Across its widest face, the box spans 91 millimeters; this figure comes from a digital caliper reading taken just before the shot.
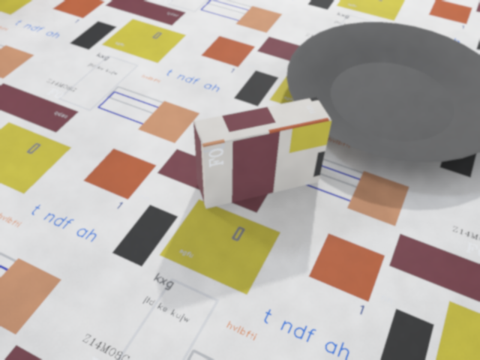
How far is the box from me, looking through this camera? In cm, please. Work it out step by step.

Physical size = 9.1 cm (from the question)
Edges: (197, 165), (327, 139)
Apparent size = √((327 − 197)² + (165 − 139)²) = 133 px
Focal length ≈ 500 px
Distance from the camera = focal length × physical size ÷ apparent size = 500 × 9.1 ÷ 133 = 34.2 cm
